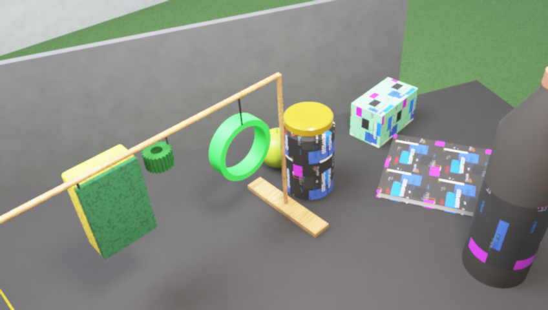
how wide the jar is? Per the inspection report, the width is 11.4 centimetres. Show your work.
Real size = 11.4 cm (from the question)
Answer: 11.4 cm
